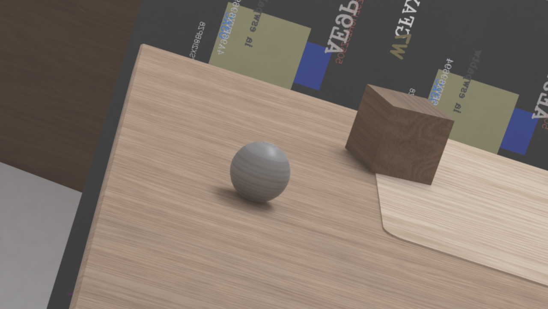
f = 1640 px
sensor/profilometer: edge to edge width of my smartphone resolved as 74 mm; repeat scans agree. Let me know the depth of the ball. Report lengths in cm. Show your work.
Physical size ≈ 3.9 cm
Edges: (230, 171), (290, 171)
Size in the image = 290 − 230 = 60 px
Distance from the camera = focal length × physical size ÷ size in the image = 1640 × 3.9 ÷ 60 = 106.6 cm
